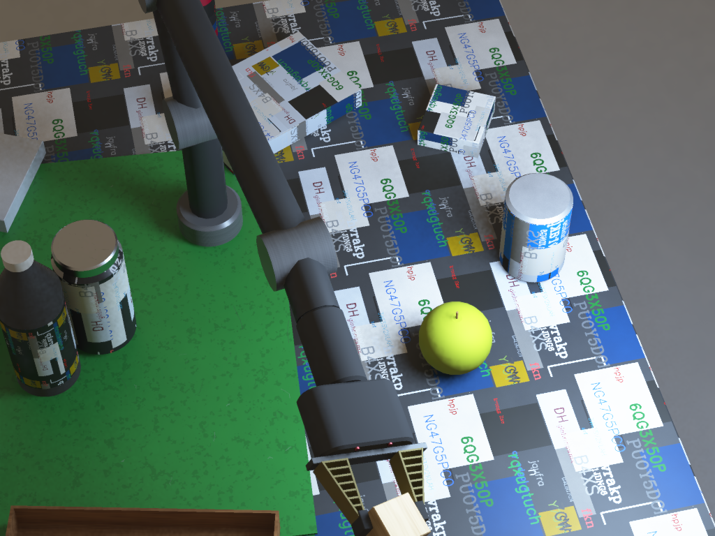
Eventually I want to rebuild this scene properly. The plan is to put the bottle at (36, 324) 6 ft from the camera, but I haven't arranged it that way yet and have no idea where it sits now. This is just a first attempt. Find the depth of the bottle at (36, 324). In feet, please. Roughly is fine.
roughly 5 ft

